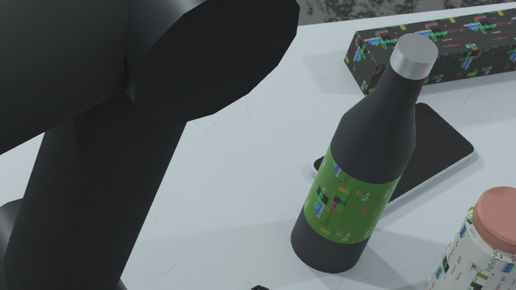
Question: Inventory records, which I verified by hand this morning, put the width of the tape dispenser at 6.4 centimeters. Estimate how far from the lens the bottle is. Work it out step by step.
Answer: Physical span ≈ 5.9 cm
Endpoints: (334, 135), (404, 169)
Span in pixels = √((404 − 334)² + (169 − 135)²) = 78 px
Focal length ≈ 1530 px
Distance from the camera = focal length × physical span / span in pixels = 1530 × 5.9 / 78 = 115.7 cm
